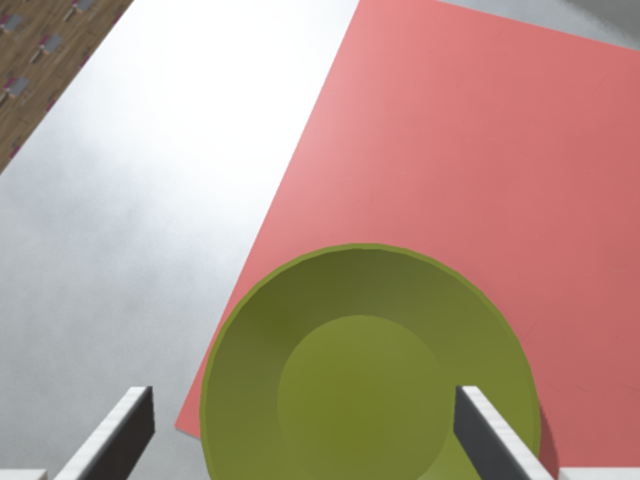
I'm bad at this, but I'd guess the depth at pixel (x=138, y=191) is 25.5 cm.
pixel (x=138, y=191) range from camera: 25.8 cm
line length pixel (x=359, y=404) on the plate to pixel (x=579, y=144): 18.7 cm
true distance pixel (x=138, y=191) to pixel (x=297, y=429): 16.4 cm
